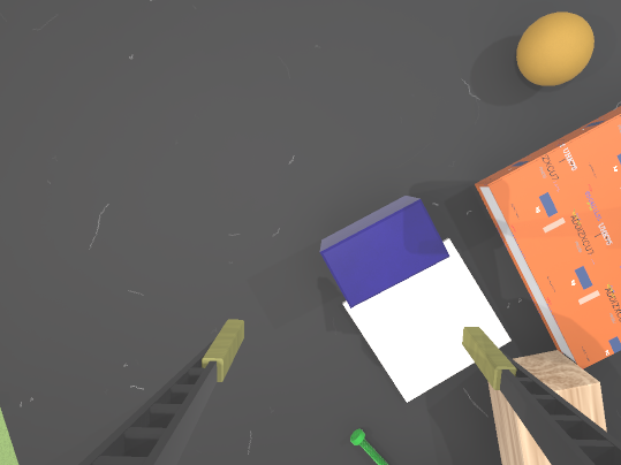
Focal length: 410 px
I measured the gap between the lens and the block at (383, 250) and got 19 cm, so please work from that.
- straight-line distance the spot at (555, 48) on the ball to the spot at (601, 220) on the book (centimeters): 9
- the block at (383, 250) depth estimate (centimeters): 19
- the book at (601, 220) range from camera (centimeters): 20.3
